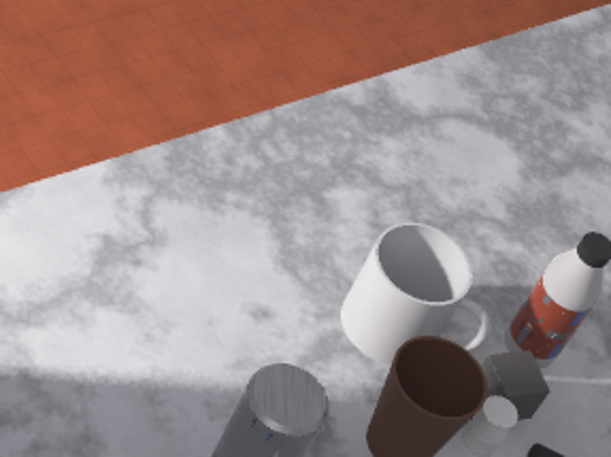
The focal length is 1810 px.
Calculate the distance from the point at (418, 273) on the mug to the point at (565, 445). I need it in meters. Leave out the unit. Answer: 0.2
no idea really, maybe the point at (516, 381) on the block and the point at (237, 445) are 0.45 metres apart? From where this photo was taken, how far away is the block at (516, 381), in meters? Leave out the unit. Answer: 1.58
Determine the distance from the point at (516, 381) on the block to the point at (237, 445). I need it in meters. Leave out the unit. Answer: 0.29
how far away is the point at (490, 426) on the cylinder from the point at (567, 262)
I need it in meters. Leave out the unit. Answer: 0.16
